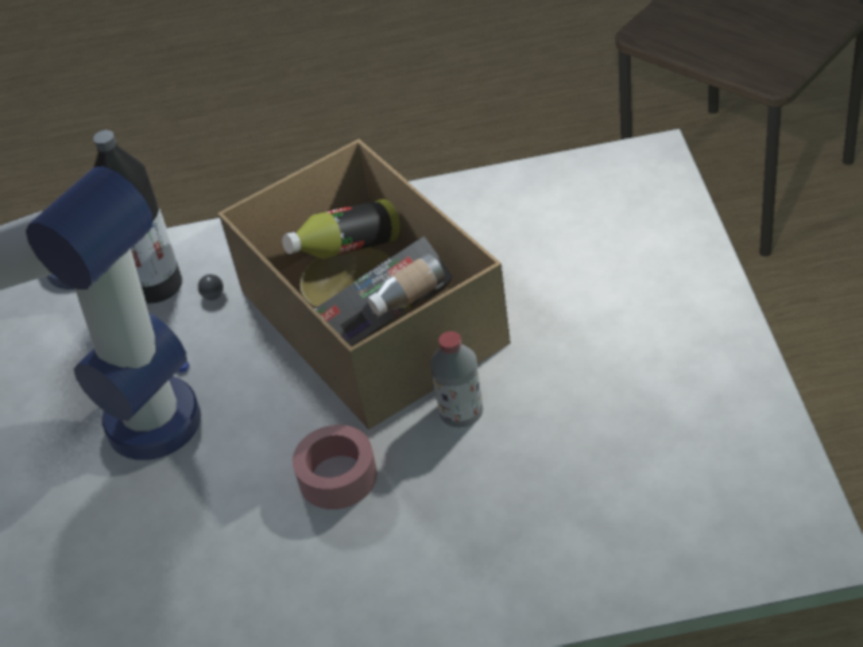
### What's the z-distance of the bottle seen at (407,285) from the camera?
2.1 metres

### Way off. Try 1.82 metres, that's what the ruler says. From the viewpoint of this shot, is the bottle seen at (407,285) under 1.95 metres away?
yes

